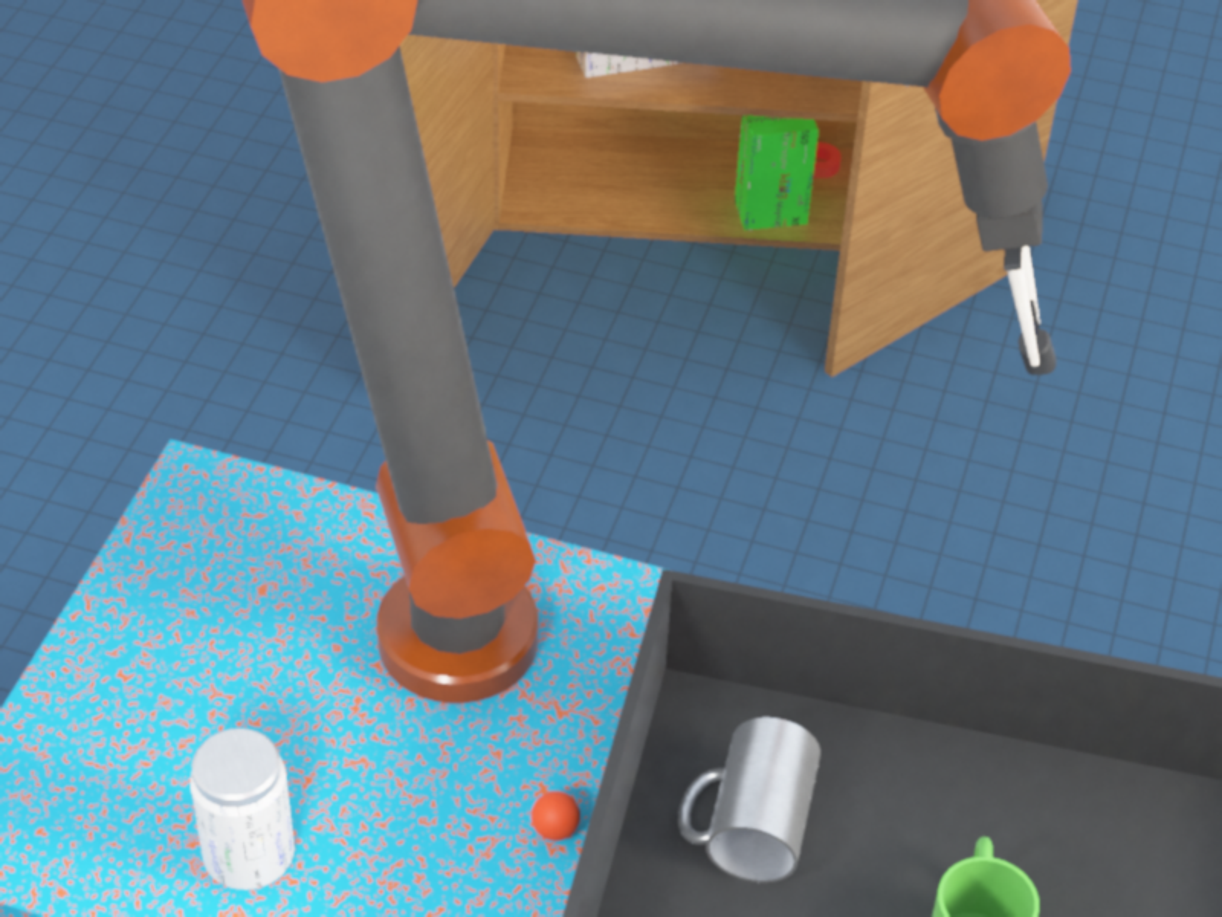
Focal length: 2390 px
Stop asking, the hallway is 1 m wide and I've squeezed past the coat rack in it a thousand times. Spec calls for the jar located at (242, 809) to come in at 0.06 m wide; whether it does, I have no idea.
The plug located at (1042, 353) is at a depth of 2 m.
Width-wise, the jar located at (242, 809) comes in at 0.07 m.
